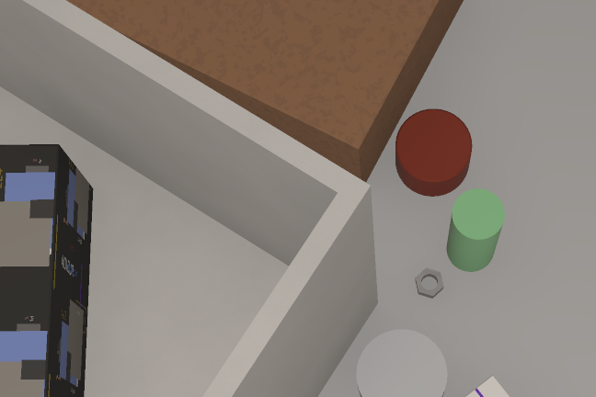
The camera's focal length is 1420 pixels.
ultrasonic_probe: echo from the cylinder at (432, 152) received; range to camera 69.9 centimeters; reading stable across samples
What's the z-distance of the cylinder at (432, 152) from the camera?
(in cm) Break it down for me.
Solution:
Depth = 69.9 cm, as given
So the depth is 69.9 cm.
